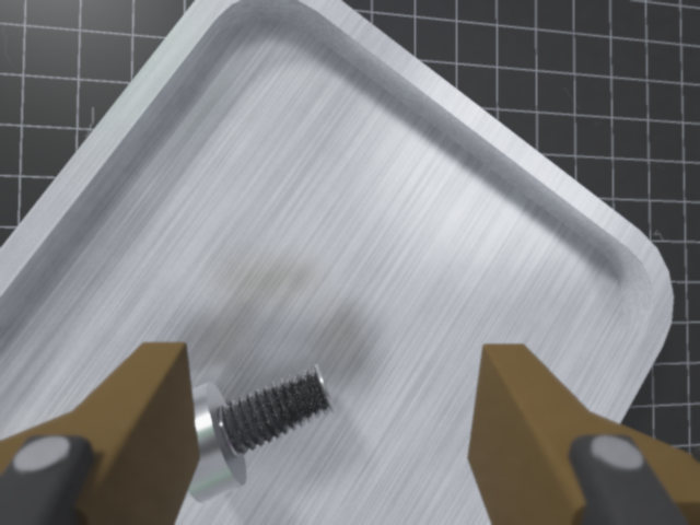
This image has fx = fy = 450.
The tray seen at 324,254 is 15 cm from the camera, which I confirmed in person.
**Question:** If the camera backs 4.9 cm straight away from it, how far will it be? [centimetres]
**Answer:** 19.9 cm.

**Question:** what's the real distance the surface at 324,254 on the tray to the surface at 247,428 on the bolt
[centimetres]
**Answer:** 5.8 cm.

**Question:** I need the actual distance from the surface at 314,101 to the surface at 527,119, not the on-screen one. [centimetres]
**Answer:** 7.9 cm.

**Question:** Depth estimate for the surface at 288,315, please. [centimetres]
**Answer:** 14.7 cm.

